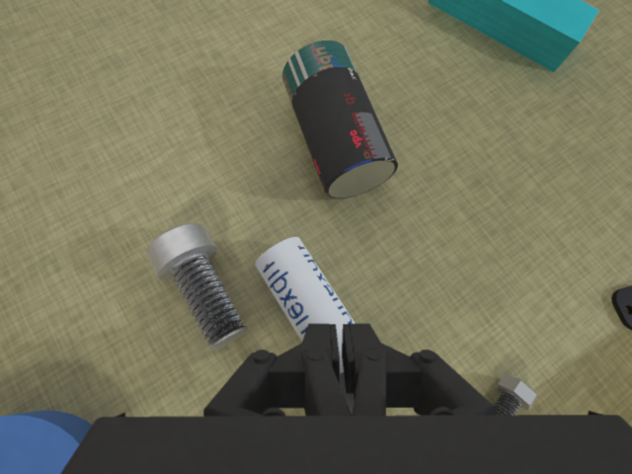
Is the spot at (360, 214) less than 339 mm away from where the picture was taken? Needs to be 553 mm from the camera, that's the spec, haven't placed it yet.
yes

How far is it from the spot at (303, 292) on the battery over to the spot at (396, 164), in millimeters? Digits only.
66

